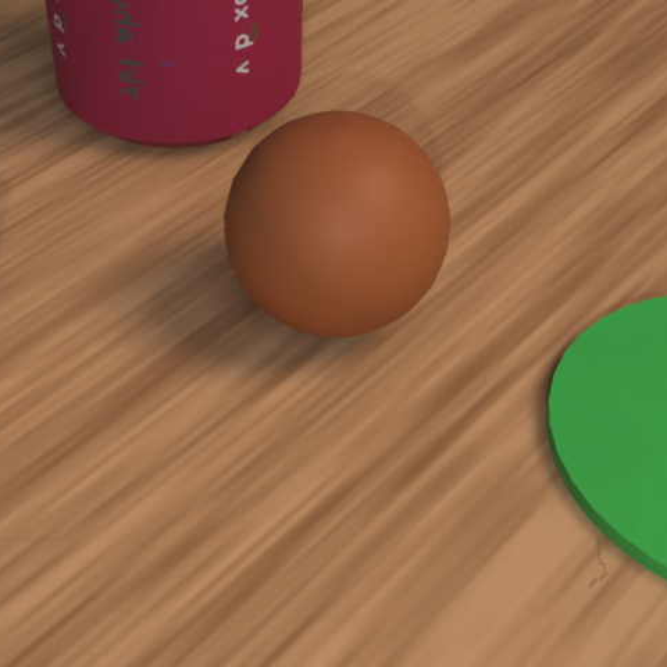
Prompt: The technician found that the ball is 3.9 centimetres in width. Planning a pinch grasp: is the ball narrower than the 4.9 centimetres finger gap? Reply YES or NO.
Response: YES

